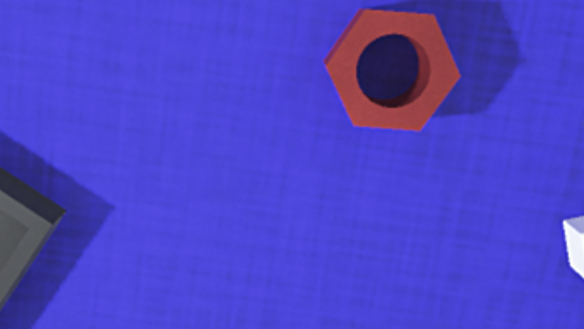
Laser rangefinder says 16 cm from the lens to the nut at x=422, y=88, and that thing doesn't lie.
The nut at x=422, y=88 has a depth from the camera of 16 cm.
